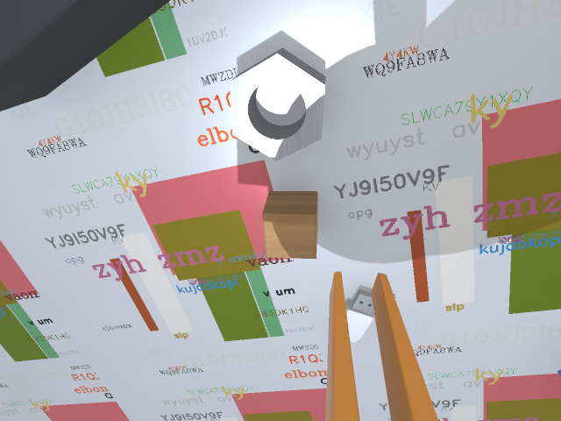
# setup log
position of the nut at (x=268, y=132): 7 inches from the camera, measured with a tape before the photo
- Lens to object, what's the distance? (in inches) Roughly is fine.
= 7
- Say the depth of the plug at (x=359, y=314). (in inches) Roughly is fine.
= 9
